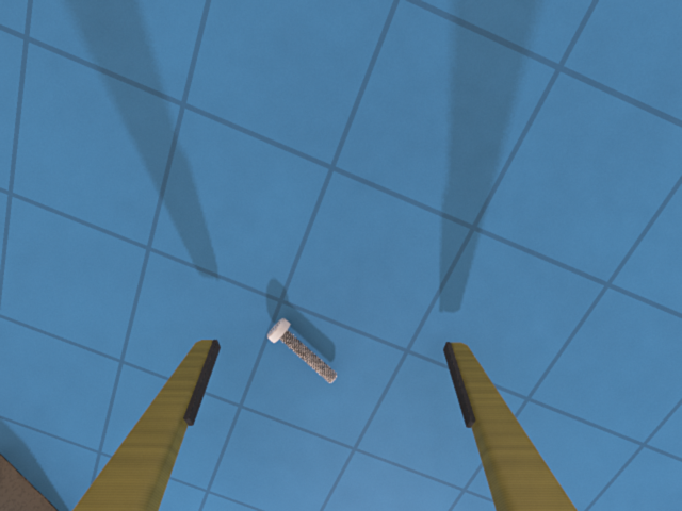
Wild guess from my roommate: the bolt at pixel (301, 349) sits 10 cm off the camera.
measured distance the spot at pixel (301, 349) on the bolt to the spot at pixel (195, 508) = 11.2 cm.
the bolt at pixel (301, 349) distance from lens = 11.8 cm.
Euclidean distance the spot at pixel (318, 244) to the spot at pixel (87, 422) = 14 cm.
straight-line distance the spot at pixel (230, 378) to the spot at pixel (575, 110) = 16.3 cm.
